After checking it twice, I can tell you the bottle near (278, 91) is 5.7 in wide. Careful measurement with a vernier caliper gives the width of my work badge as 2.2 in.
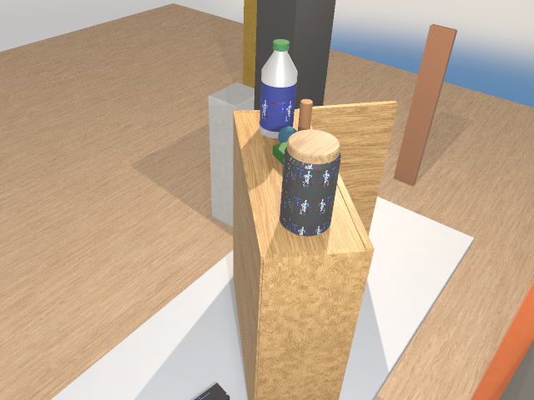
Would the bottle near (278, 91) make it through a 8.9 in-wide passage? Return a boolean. true
